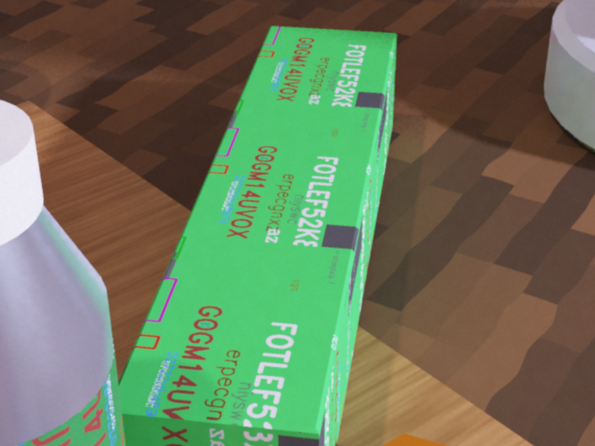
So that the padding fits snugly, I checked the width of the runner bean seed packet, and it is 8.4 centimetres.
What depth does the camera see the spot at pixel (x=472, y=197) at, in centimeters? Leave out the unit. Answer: 38.2
